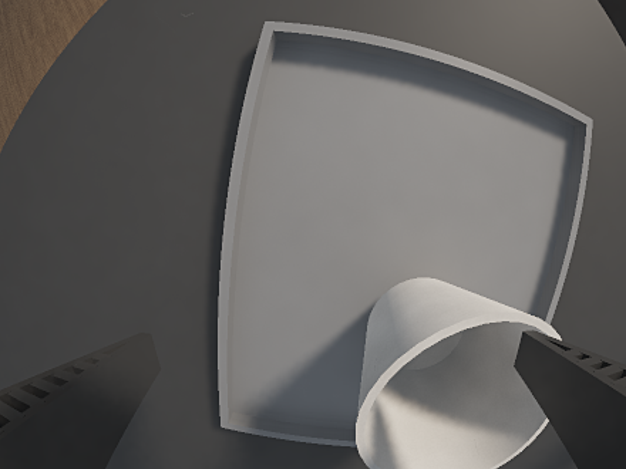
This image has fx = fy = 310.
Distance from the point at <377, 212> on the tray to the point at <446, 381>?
99 millimetres
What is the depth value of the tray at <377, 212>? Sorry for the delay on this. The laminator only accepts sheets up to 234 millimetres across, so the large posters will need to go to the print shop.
151 millimetres
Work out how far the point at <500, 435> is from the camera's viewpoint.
97 millimetres
